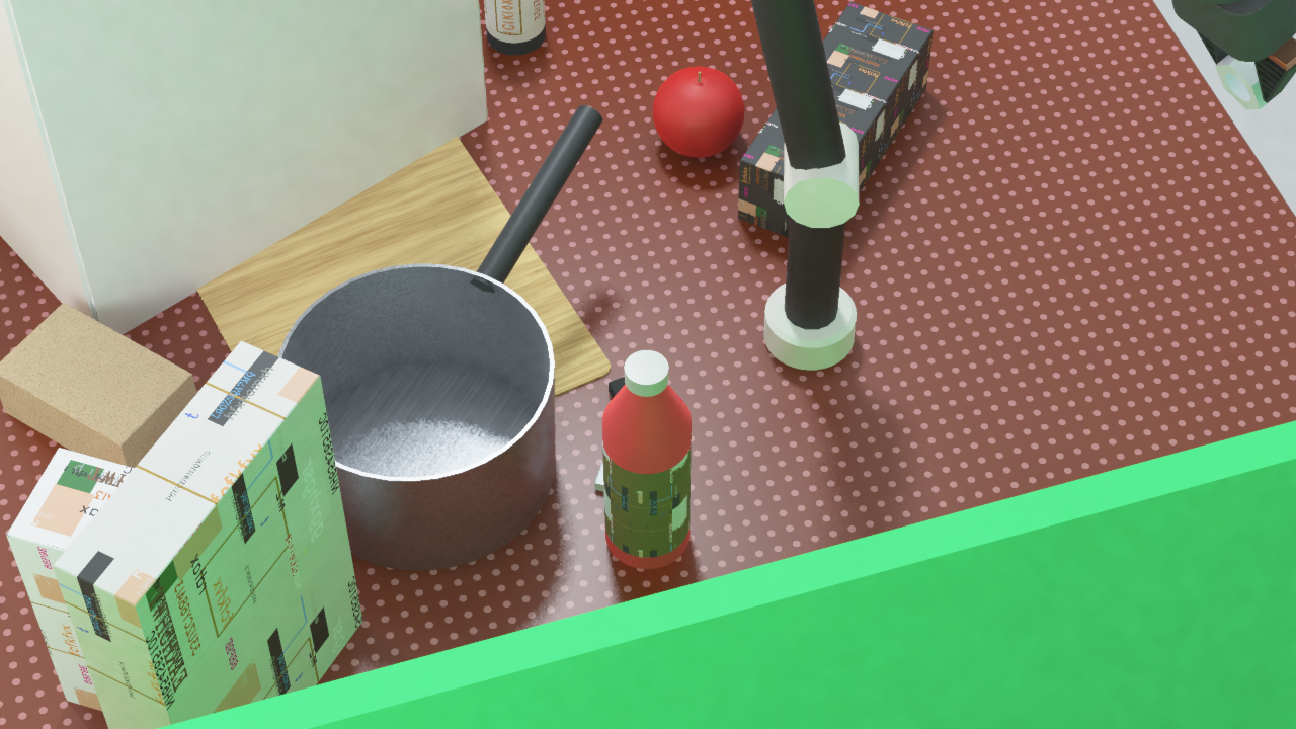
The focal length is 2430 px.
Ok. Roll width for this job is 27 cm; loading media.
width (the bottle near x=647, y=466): 6 cm
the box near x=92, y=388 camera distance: 181 cm
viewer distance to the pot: 187 cm
